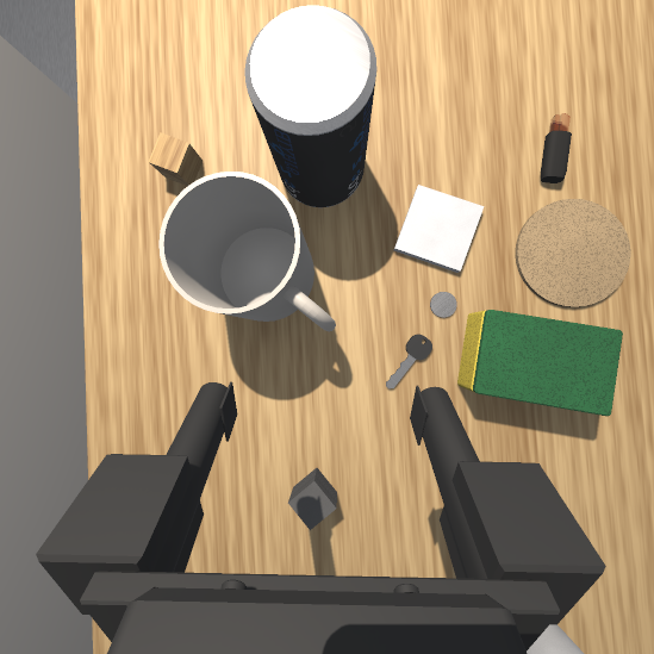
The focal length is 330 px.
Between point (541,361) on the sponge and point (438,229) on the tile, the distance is 0.128 m.
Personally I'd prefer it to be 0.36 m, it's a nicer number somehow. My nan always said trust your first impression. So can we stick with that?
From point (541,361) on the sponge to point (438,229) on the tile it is 0.128 m.
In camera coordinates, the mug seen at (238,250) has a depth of 0.284 m.
